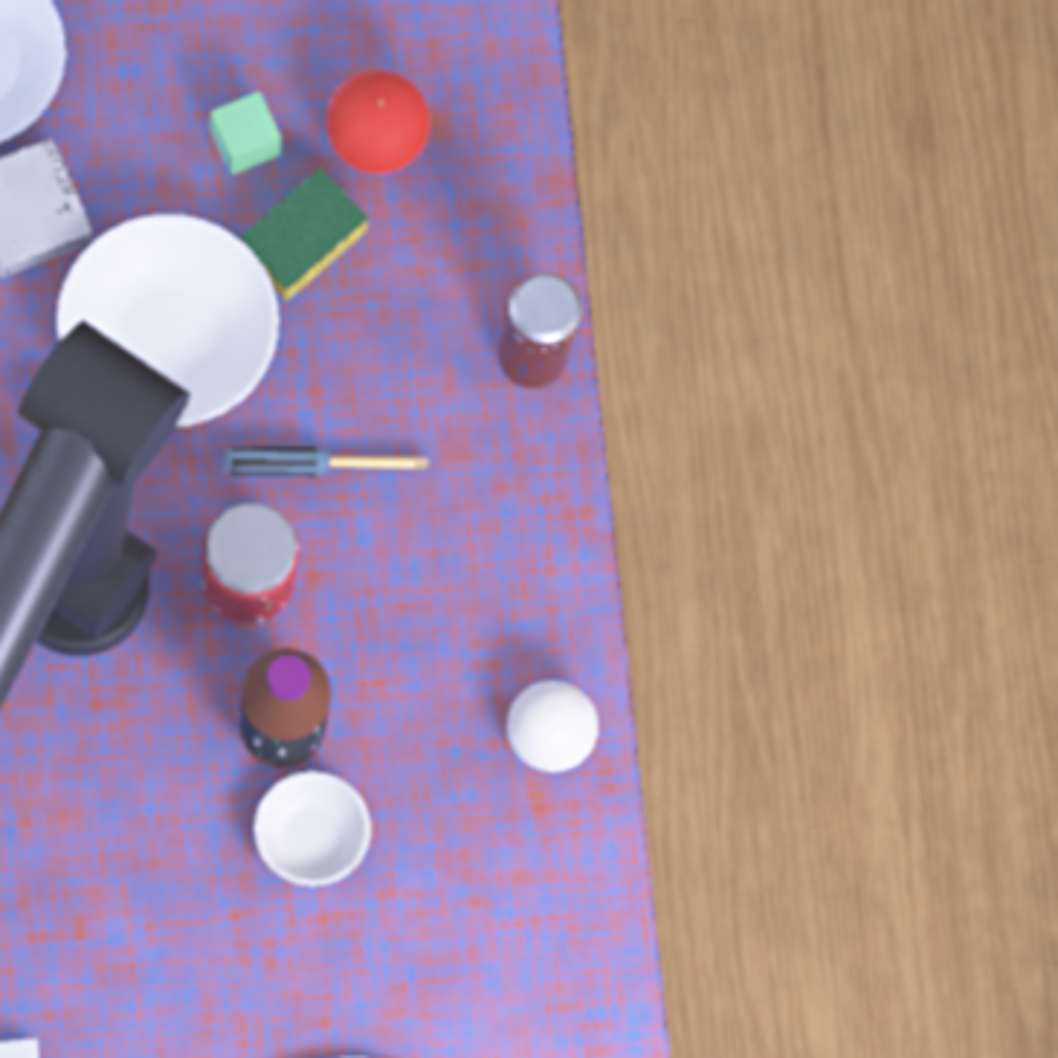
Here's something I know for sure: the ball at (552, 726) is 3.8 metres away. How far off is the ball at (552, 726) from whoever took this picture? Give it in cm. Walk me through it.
Distance = 380.0 cm (given)
No estimate is needed, so the answer is 380.0 cm.
